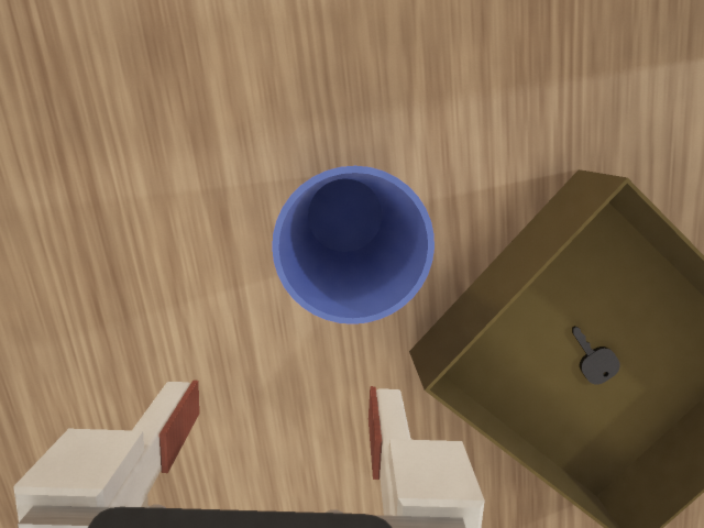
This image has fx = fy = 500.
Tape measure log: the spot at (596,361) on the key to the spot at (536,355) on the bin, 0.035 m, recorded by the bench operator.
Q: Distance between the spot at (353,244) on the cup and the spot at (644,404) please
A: 0.202 m
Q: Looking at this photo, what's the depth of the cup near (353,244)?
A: 0.26 m
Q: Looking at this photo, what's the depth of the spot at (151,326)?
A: 0.269 m
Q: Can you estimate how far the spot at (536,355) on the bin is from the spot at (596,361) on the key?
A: 0.035 m
